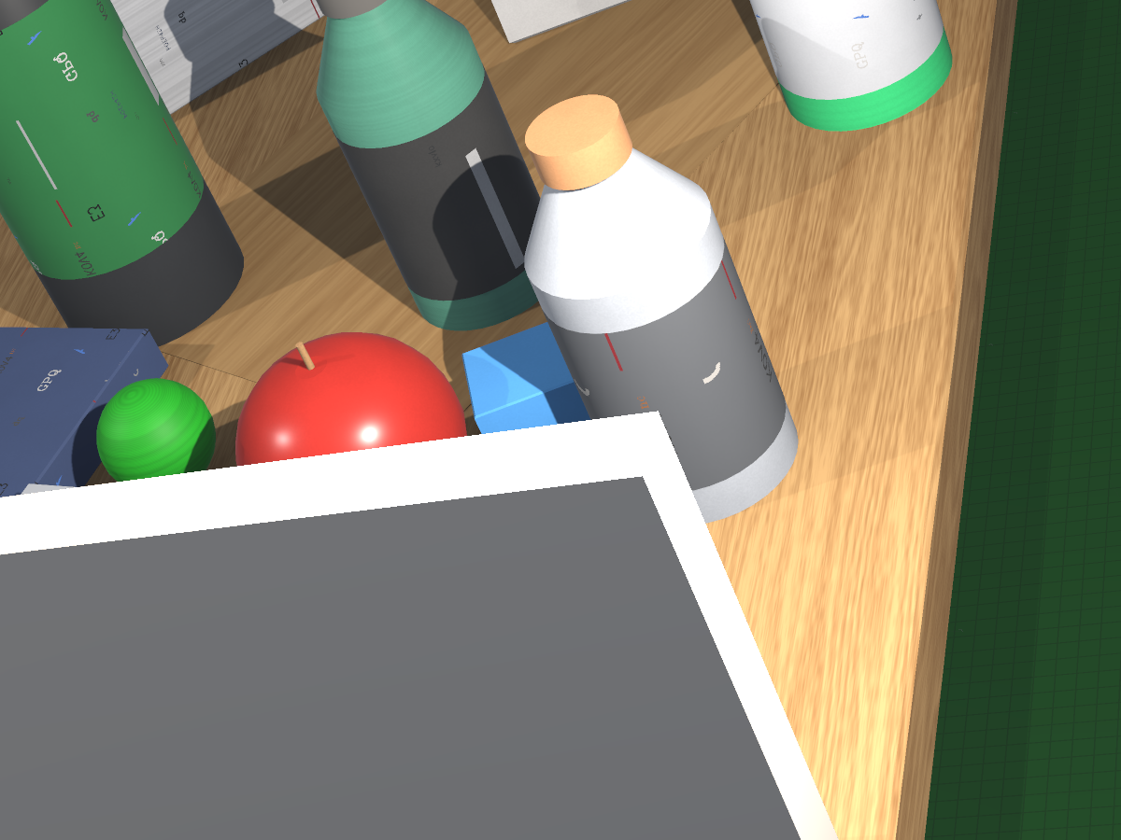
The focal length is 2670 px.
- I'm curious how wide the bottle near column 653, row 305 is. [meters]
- 0.06 metres
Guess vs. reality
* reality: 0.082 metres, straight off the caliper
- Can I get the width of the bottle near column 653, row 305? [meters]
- 0.082 metres
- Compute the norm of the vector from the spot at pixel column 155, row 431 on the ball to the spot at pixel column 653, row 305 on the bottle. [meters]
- 0.305 metres
